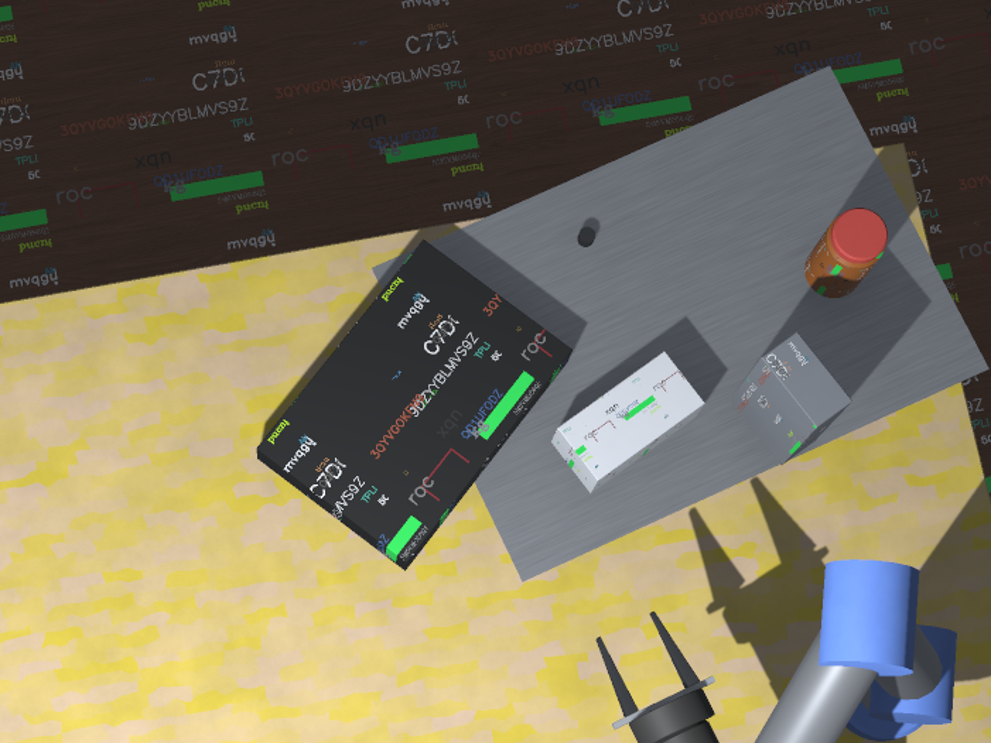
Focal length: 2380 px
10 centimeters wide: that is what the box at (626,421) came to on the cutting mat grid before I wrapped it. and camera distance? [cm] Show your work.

True size ~ 10.0 cm (from the question)
Edge pixels: (607, 393), (648, 450)
Apparent size = sqrt((648 - 607)**2 + (450 - 393)**2) = 70 px
Distance = focal length * true size / apparent size = 2380 * 10.0 / 70 = 340.0 cm
